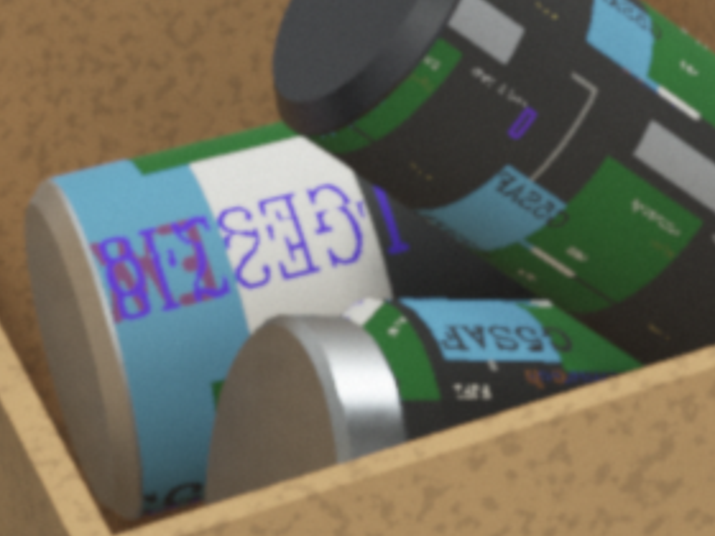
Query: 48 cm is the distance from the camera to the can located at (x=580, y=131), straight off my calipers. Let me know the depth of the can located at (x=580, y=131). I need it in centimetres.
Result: 48 centimeters
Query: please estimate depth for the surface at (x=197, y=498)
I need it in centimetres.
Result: about 59.6 centimeters
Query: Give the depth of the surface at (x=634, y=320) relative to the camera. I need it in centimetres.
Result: about 49.9 centimeters
